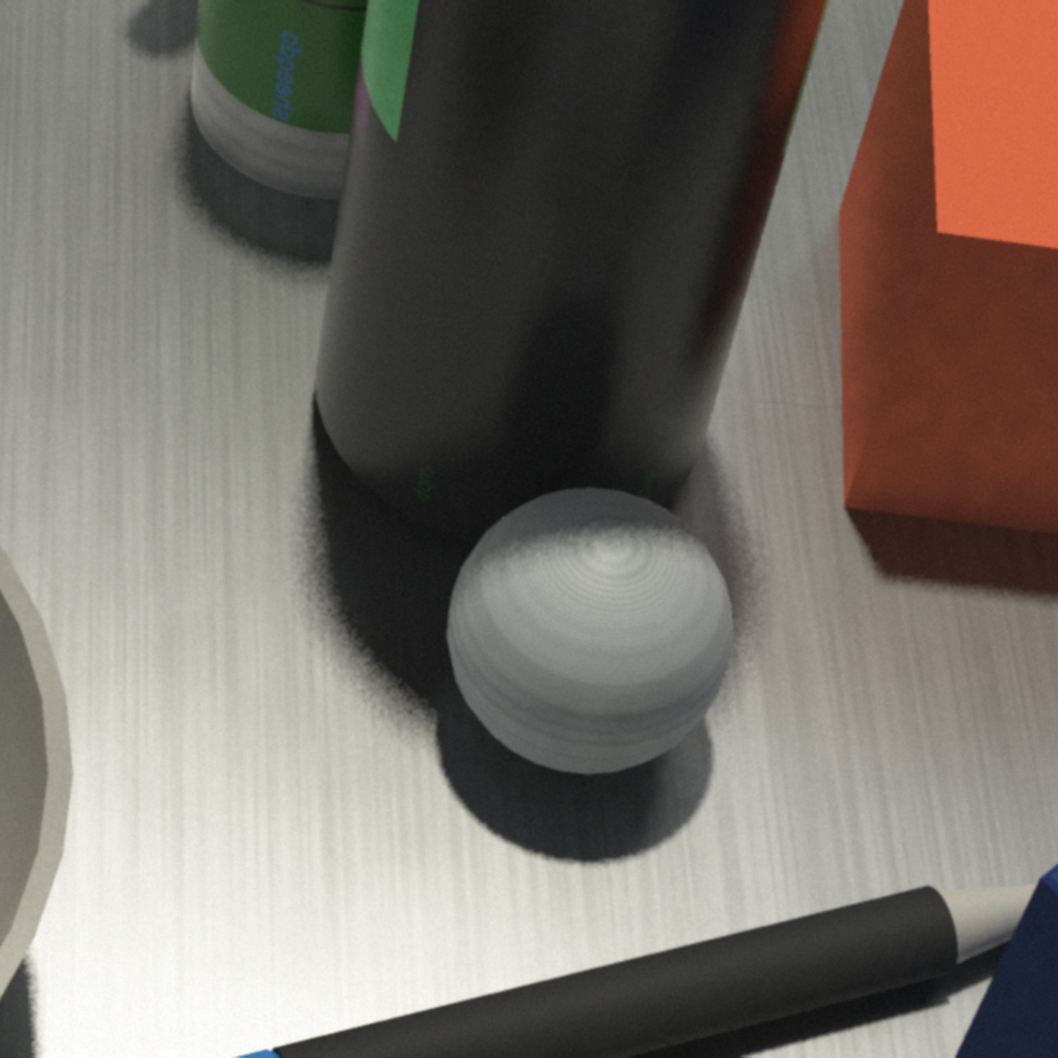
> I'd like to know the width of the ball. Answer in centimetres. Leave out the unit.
3.9
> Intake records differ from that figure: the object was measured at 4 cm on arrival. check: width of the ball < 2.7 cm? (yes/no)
No
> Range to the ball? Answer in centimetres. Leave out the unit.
47.7
